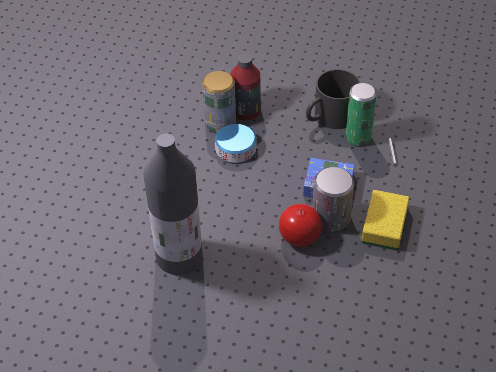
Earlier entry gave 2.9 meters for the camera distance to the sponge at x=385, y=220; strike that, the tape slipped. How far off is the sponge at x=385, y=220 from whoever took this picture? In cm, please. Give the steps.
True size ~ 7.1 cm
Opposite edges: (367, 215), (404, 224)
Size in pixels = sqrt((404 - 367)**2 + (224 - 215)**2) = 38 px
Focal length ~ 930 px
Depth = focal length * true size / size in pixels = 930 * 7.1 / 38 = 173.8 cm
